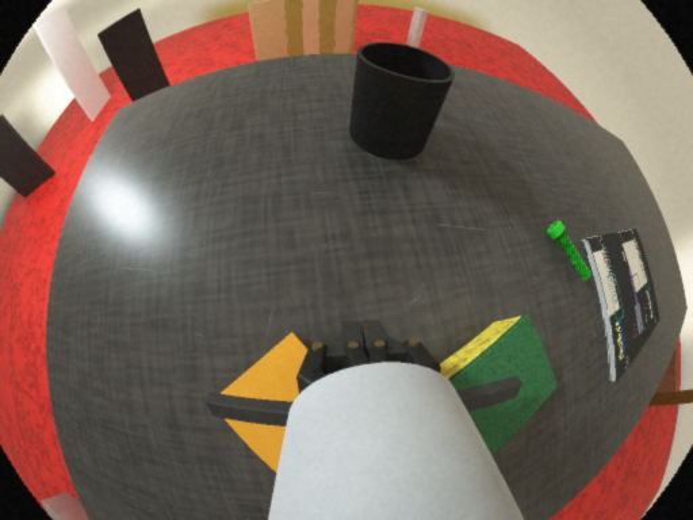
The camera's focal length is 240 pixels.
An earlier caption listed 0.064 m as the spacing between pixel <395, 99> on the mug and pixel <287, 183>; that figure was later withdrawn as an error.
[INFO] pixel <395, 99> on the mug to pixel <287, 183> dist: 0.099 m
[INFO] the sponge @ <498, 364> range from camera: 0.103 m
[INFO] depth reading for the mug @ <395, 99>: 0.134 m
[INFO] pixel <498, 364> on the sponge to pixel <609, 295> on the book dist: 0.214 m
